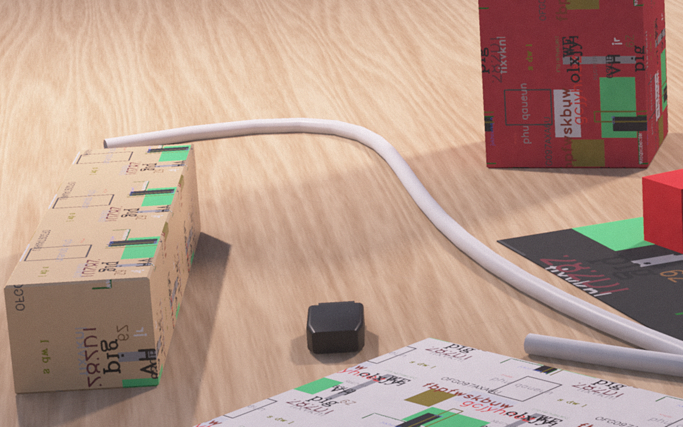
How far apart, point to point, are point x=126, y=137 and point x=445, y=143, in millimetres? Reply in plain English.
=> Somewhere around 151 mm.
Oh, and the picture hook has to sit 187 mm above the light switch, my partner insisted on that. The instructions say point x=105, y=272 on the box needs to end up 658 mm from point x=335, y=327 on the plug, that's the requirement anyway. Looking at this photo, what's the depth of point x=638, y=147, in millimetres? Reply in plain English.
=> I'd estimate 952 mm.
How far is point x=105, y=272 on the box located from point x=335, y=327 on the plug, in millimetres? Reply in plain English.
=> approx 78 mm
